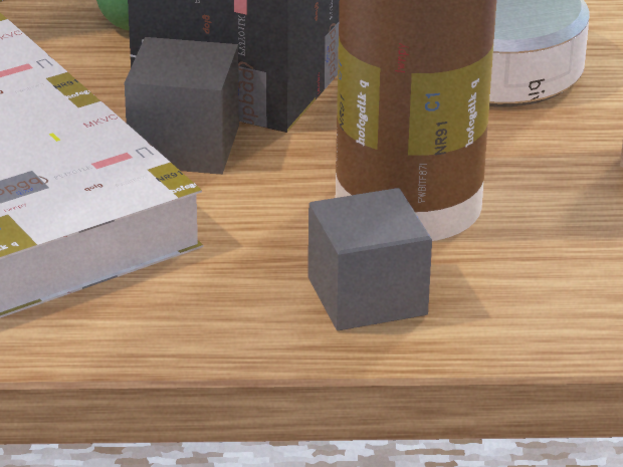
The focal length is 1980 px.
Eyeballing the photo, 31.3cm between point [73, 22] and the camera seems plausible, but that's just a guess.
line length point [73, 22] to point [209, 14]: 12.6cm.
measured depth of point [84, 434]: 74.7cm.
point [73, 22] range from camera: 97.4cm.
